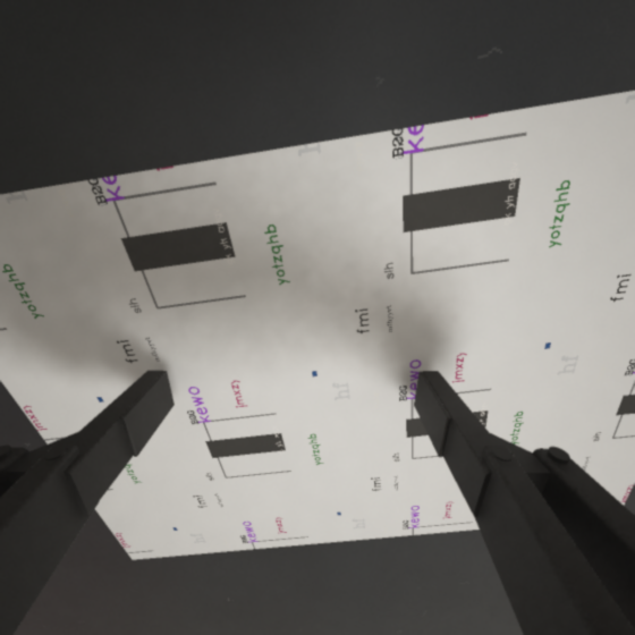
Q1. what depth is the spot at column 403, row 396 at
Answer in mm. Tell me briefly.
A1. The depth of the spot at column 403, row 396 is 127 mm.

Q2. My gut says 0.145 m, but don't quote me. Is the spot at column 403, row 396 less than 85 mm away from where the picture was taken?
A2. No

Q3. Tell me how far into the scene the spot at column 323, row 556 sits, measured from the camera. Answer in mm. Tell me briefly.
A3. Measured from the camera, the spot at column 323, row 556 is 180 mm away.

